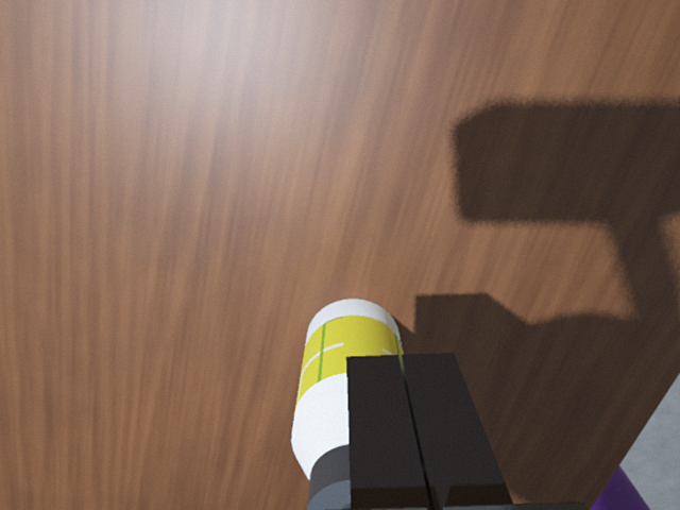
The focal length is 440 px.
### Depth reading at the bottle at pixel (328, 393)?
The distance between the lens and the bottle at pixel (328, 393) is 15 cm.

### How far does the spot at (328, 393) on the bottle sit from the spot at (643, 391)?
The 3D distance between the spot at (328, 393) on the bottle and the spot at (643, 391) comes to 17.7 cm.

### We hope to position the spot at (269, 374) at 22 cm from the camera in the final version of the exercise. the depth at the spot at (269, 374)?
The range from the camera to the spot at (269, 374) is 22.5 cm.

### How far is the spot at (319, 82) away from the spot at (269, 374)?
A straight line from the spot at (319, 82) to the spot at (269, 374) would be 14.1 cm long.

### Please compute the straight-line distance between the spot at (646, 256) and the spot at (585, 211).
The distance from the spot at (646, 256) to the spot at (585, 211) is 3.7 cm.

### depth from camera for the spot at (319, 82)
The depth of the spot at (319, 82) is 17.2 cm.

